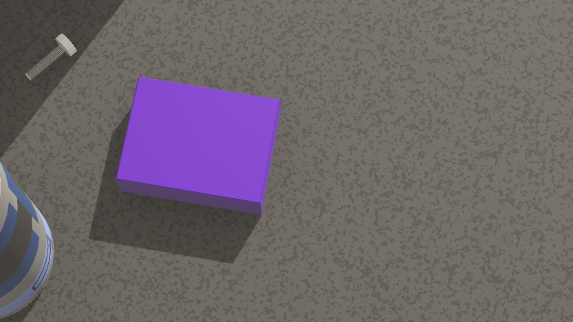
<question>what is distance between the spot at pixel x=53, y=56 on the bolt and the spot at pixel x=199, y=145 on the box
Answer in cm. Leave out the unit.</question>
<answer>9.5</answer>
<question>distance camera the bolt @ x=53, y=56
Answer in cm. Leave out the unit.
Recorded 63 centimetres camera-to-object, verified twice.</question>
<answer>63</answer>
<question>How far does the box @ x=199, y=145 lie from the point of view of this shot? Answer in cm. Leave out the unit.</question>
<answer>60.1</answer>
